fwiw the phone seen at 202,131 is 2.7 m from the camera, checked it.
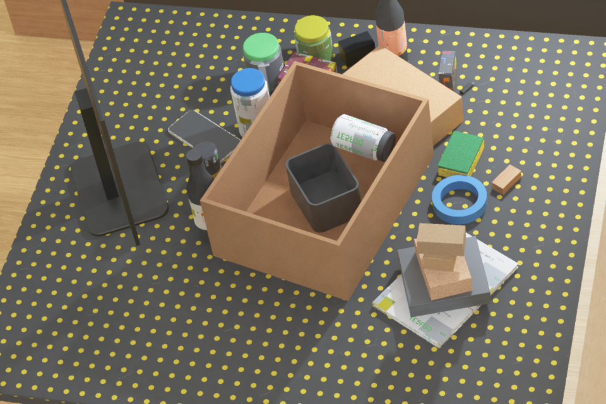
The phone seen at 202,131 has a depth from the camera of 2.7 m.
